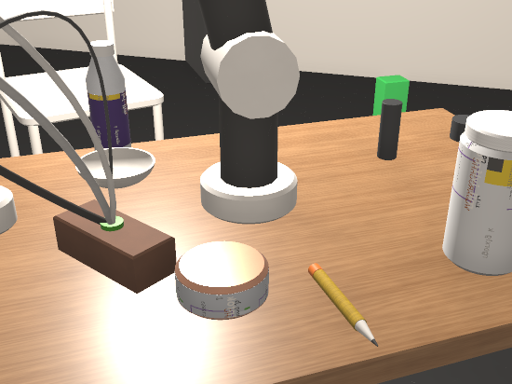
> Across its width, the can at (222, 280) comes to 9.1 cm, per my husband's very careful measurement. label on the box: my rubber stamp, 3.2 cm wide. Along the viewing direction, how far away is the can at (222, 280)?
~63.7 cm.
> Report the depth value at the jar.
~67.3 cm.
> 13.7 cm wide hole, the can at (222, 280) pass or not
Yes.
